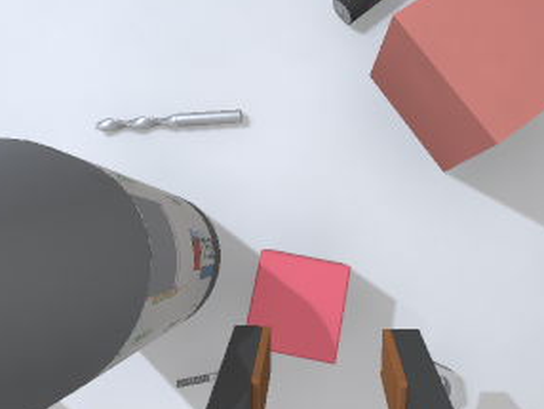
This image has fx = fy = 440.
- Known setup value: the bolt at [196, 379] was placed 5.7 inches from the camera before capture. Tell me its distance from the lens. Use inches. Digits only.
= 5.7
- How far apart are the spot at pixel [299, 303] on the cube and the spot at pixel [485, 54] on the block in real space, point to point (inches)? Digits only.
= 3.3
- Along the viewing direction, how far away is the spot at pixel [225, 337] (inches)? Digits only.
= 5.8
